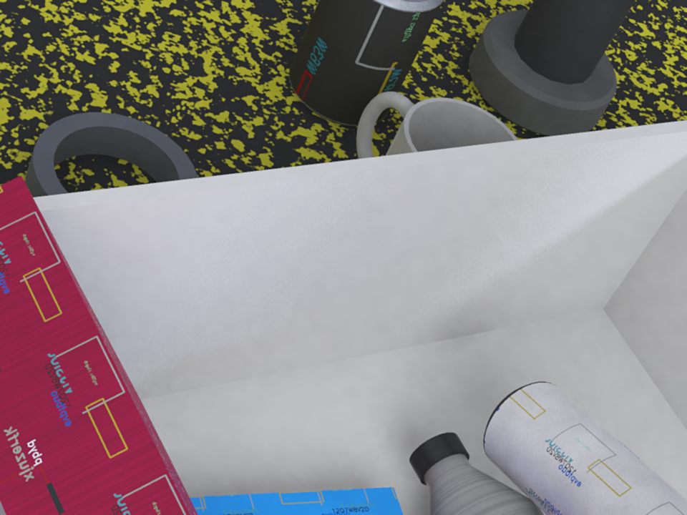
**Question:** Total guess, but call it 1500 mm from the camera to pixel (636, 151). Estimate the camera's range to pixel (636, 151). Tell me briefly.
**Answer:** Close to 929 mm.

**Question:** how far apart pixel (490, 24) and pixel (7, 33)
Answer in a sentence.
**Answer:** The distance is about 349 mm.

